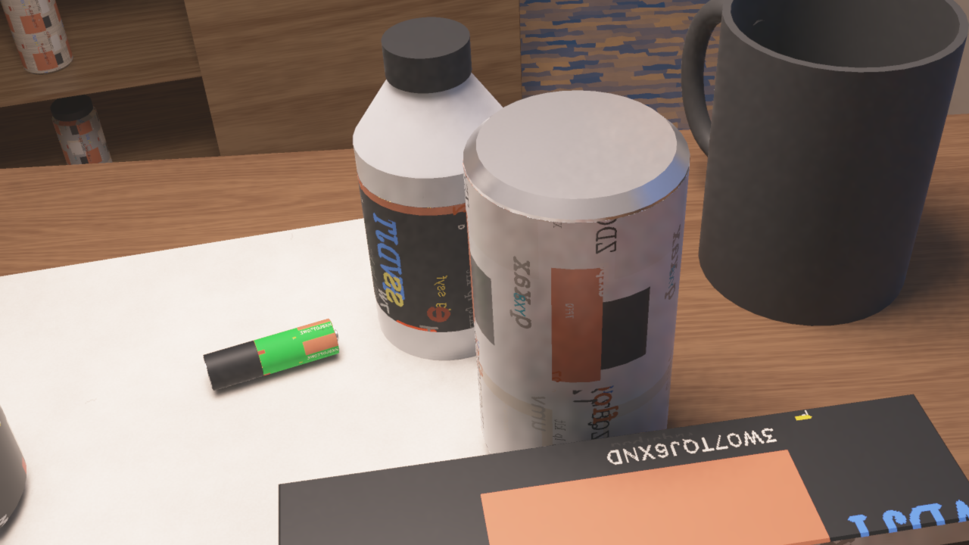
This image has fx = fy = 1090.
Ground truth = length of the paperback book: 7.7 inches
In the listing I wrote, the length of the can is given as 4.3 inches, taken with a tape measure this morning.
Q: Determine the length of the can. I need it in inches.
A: 4.3 inches
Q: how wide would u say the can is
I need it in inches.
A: 2.5 inches
